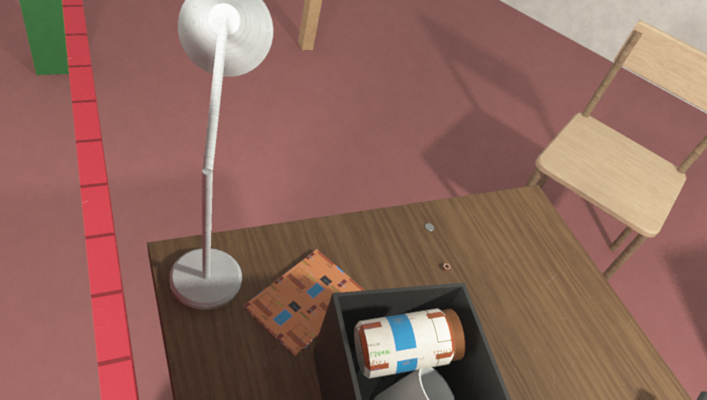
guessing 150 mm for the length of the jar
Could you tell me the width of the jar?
roughly 70 mm
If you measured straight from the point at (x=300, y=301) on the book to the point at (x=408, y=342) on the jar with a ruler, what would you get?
roughly 271 mm
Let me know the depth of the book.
roughly 966 mm
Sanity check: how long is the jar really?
roughly 140 mm
